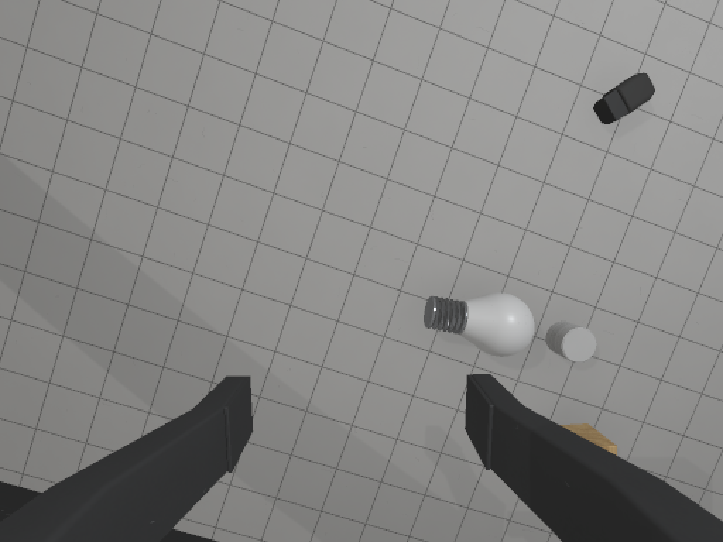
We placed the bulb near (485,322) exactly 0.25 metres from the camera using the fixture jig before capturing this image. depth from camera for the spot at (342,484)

The camera is 0.301 metres from the spot at (342,484).

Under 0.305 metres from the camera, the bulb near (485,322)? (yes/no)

Yes.

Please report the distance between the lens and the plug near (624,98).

0.264 metres.

